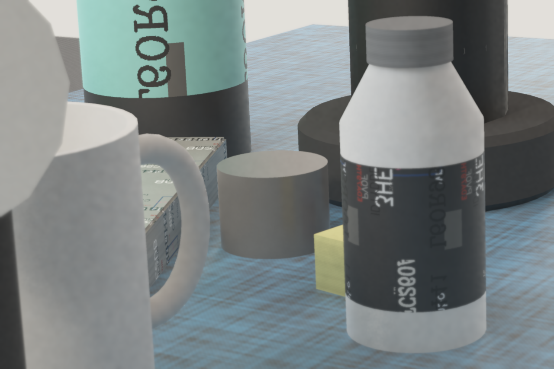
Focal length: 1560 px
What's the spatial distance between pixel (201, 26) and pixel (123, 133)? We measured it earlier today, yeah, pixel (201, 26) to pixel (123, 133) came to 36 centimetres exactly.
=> 36 centimetres
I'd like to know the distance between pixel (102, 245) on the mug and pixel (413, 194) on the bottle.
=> 13.1 centimetres
